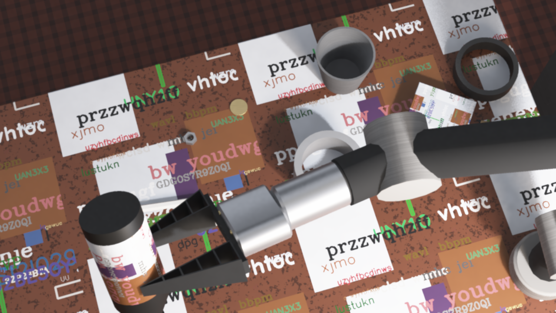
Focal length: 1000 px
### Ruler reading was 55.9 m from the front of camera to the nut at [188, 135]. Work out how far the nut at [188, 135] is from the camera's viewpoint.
I think there's been a mix-up: it looks like 55.9 inches, not 55.9 m.

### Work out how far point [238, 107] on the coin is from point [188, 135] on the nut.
3.3 inches

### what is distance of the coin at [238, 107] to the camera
56.6 inches

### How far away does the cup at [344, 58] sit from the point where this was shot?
57.5 inches

